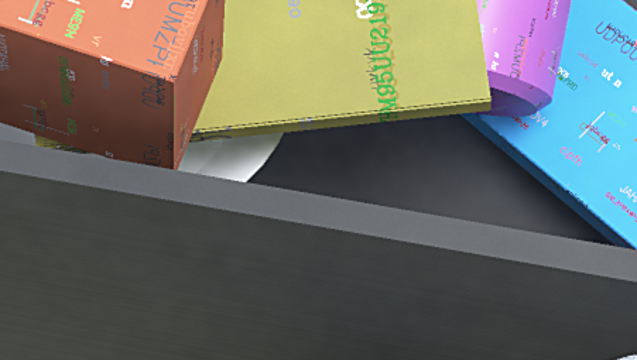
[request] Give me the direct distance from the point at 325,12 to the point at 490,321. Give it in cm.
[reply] Estimated: 17.9 centimetres.
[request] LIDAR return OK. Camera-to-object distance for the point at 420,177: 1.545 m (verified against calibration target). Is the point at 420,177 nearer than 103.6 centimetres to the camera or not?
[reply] no
